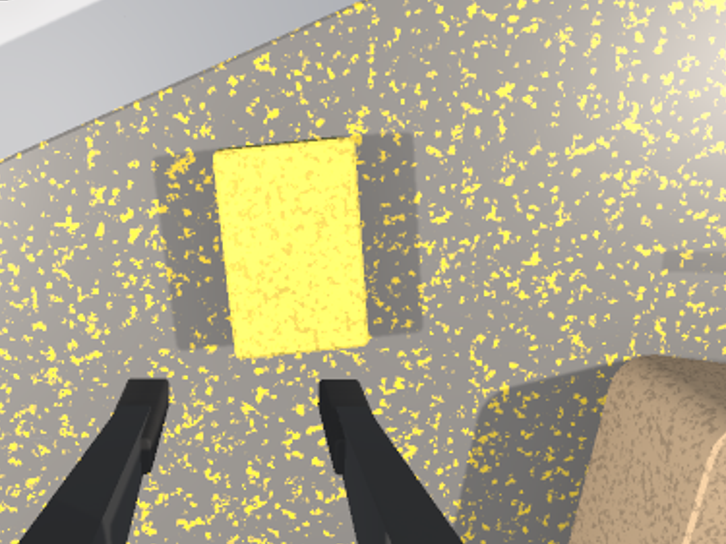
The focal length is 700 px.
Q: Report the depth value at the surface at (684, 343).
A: 411 mm.
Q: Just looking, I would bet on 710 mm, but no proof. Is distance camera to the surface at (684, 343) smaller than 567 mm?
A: yes
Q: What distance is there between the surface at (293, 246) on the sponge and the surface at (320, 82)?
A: Somewhere around 86 mm.
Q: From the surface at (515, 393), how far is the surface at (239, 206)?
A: It's about 190 mm.
